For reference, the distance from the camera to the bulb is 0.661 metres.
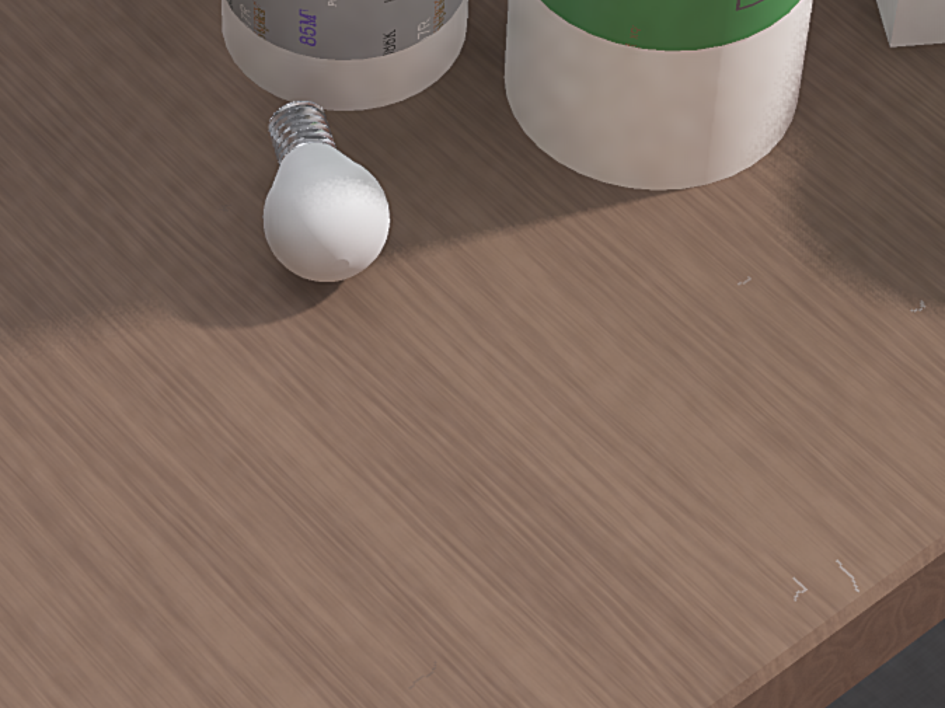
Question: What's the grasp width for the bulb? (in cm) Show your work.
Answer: Depth = 66.1 cm (given)
Endpoints: (269, 191), (382, 191)
Apparent span = 382 - 269 = 113 px
Focal length ≈ 3450 px
True span = depth × apparent span / focal length = 66.1 × 113 / 3450 = 2.2 cm
